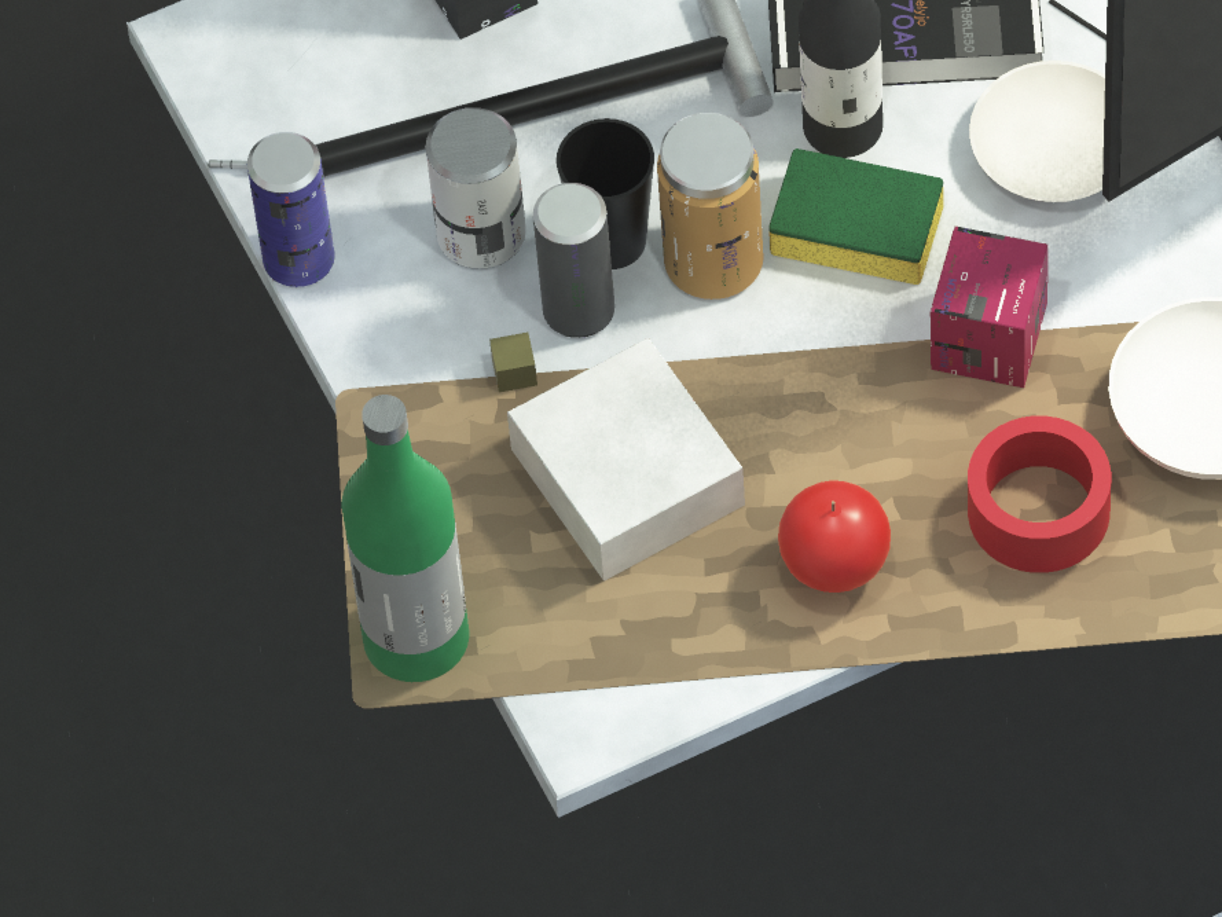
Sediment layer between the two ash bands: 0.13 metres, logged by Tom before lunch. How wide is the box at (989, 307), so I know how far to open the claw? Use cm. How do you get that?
Distance from the camera ≈ 491.7 cm
Edges: (935, 295), (1043, 317)
Span in pixels = √((1043 - 935)² + (317 - 295)²) = 110 px
Focal length ≈ 6830 px
True span = distance from the camera × span in pixels / focal length = 491.7 × 110 / 6830 = 7.9 cm
